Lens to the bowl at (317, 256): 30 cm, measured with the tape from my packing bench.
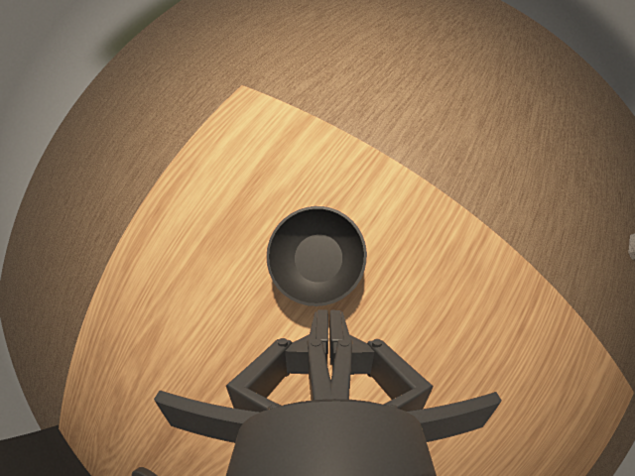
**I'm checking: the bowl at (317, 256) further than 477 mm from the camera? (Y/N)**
N

